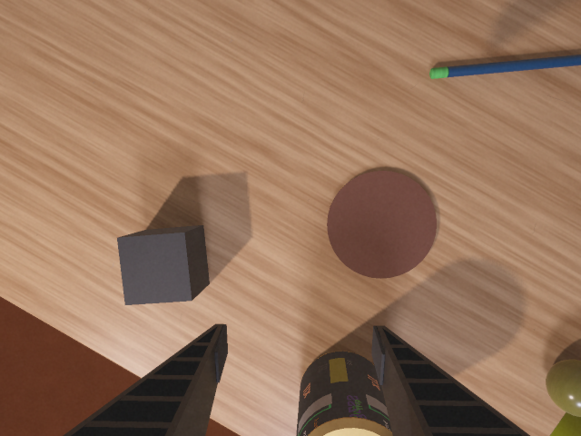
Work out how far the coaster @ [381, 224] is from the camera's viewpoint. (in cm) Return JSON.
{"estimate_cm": 34.6}
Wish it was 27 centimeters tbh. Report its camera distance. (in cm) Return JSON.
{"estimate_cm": 34.6}
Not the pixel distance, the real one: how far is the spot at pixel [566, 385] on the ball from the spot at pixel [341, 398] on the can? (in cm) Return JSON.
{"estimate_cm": 18.2}
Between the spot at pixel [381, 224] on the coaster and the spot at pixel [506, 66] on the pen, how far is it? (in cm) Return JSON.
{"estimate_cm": 15.7}
